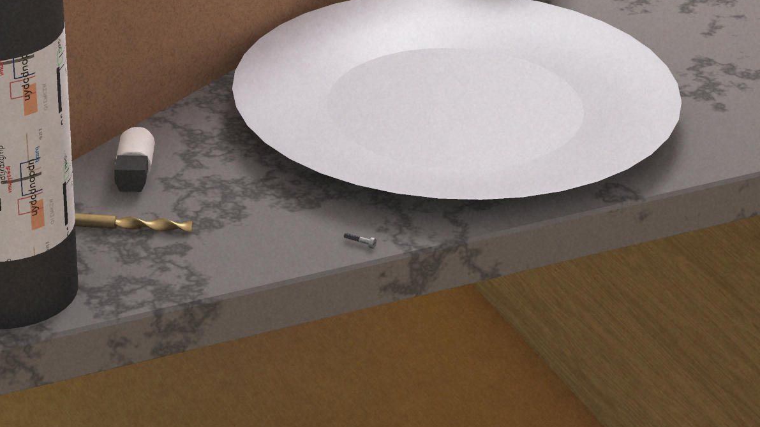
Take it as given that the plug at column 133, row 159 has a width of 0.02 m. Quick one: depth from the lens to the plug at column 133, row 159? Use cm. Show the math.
Physical span = 2.0 cm (from the question)
Edge pixels: (116, 156), (151, 162)
Apparent span = sqrt((151 - 116)^2 + (162 - 156)^2) = 36 px
Focal length: about 2170 px
Distance from the camera = focal length * physical span / apparent span = 2170 * 2.0 / 36 = 120.6 cm
